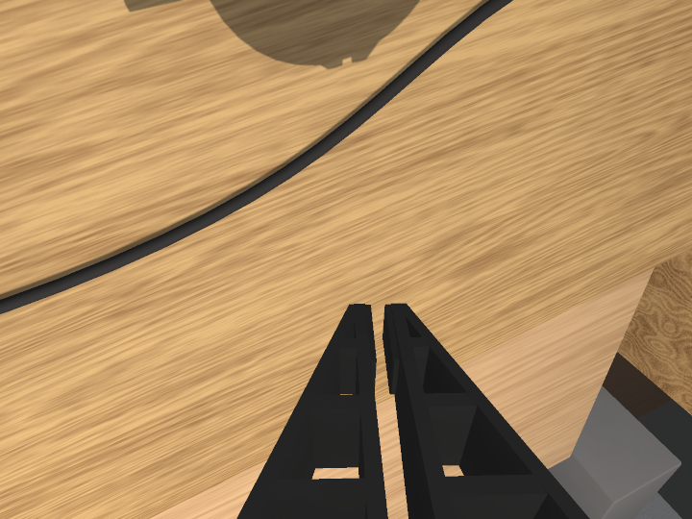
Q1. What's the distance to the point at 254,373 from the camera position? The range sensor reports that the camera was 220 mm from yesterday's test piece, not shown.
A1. 271 mm

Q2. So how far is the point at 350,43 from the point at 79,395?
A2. 229 mm

